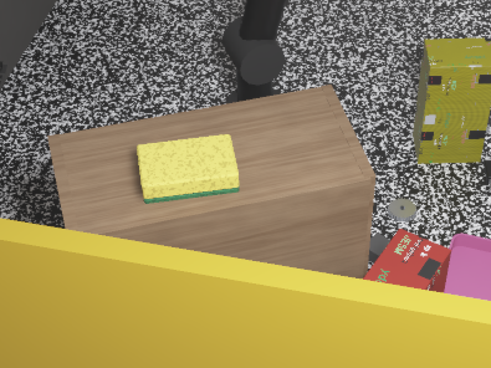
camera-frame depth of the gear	1.43m
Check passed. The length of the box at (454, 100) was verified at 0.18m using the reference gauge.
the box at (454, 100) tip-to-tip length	0.18m
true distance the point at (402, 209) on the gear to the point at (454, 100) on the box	0.16m
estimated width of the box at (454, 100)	0.1m
